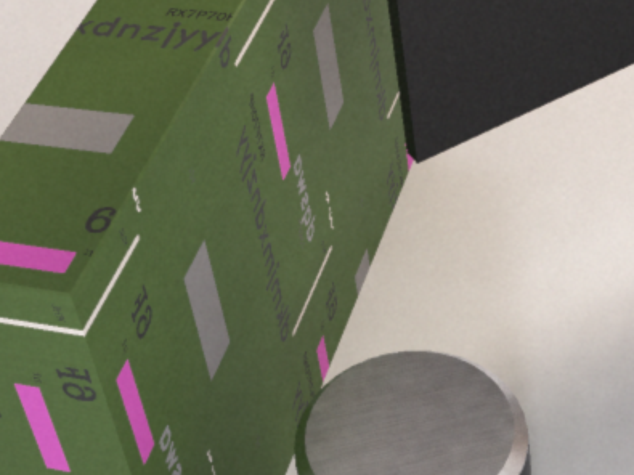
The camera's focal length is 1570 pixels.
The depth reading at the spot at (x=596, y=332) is 66.2 cm.
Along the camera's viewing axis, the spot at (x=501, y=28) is 57.8 cm out.
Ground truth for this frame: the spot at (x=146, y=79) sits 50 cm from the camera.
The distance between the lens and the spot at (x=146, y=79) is 50 cm.
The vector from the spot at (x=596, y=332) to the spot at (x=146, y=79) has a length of 25.3 cm.
